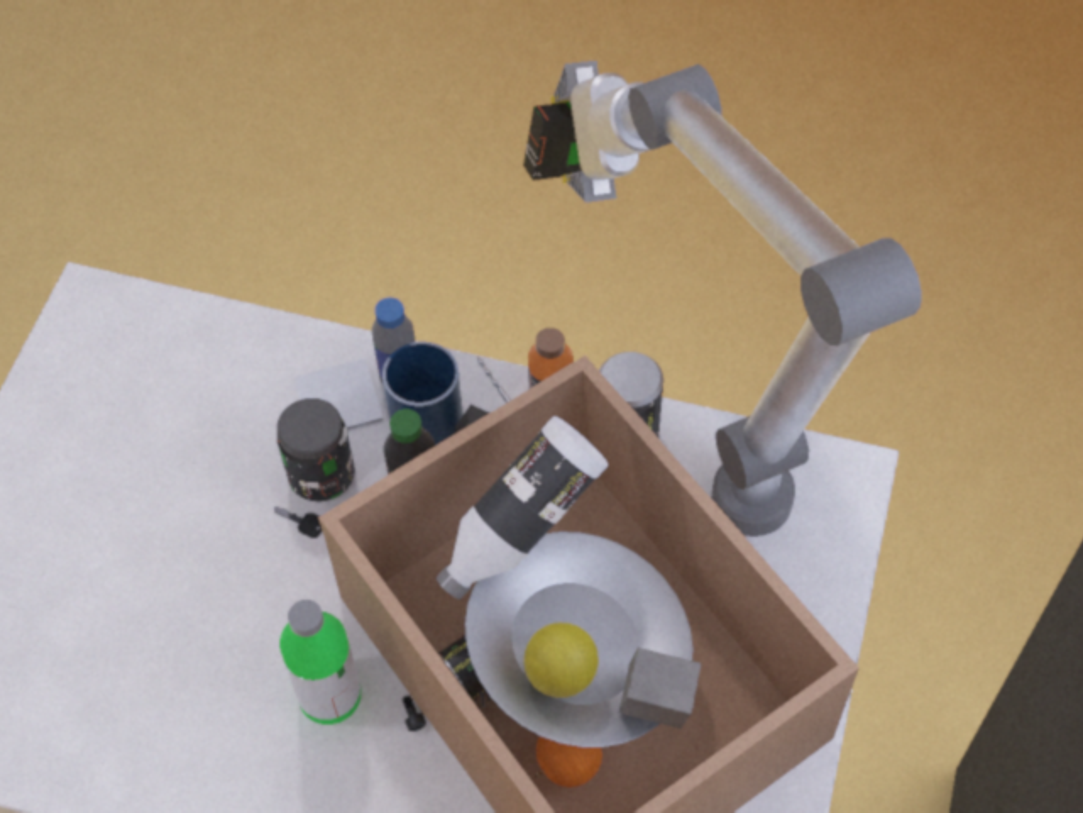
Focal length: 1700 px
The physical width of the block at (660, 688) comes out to 0.2 feet.
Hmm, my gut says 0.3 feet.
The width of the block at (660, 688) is 0.2 feet.
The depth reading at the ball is 4.9 feet.
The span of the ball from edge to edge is 0.2 feet.
